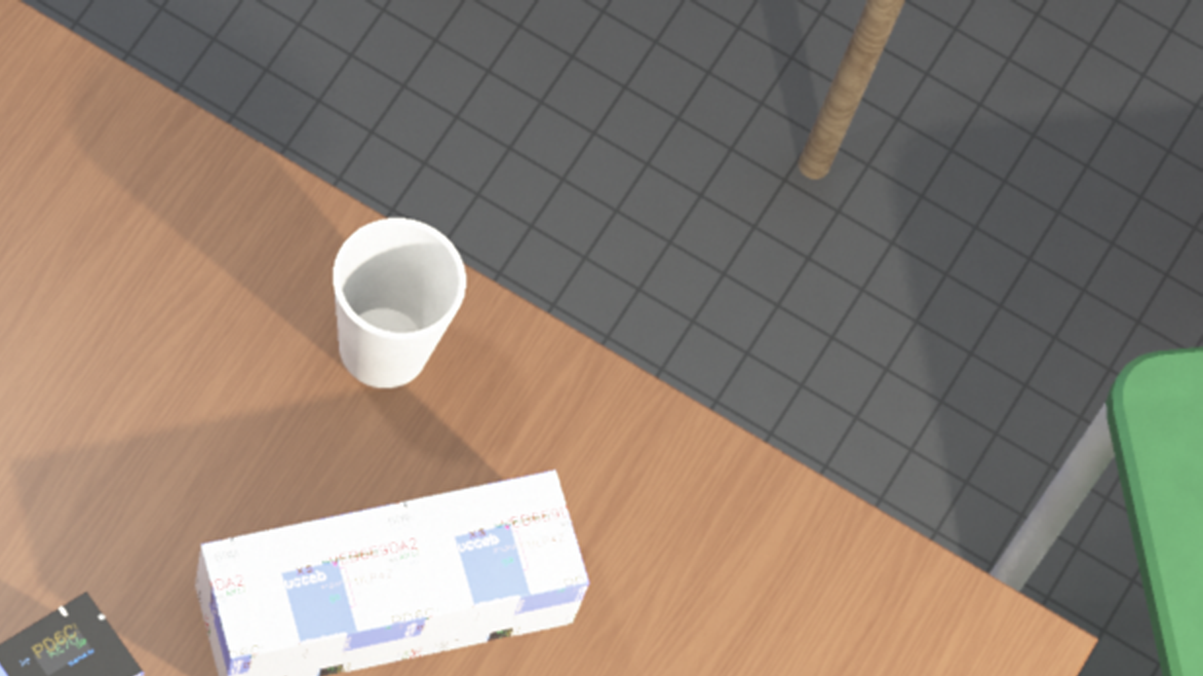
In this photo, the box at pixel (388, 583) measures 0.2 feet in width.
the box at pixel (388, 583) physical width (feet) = 0.2
